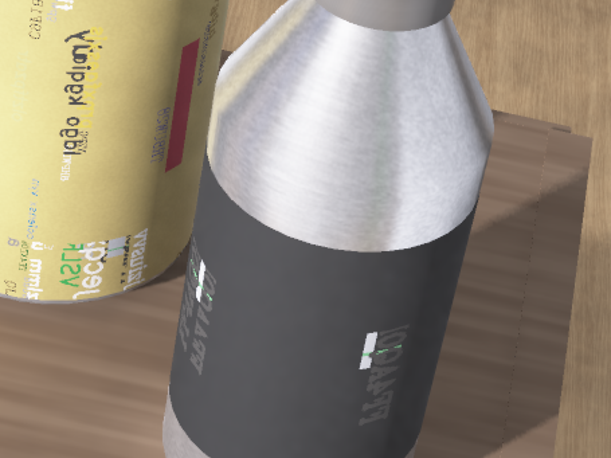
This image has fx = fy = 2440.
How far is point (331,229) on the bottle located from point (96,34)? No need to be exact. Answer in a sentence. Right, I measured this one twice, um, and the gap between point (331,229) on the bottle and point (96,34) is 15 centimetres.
I get 15 centimetres.
